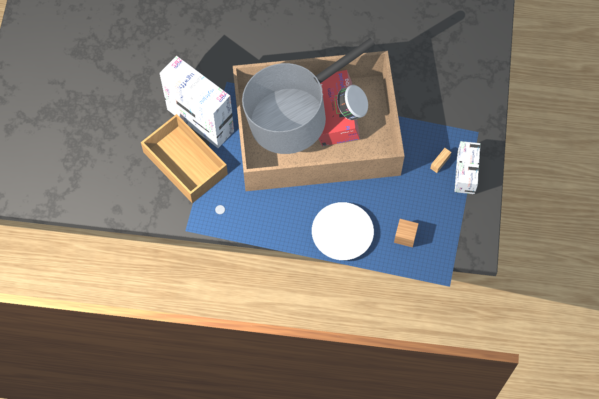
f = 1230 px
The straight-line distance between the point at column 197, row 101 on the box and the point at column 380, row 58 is 1.7 feet.
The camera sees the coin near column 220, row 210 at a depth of 10.3 feet.
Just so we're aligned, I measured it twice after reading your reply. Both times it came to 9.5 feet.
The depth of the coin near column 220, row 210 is 9.5 feet.
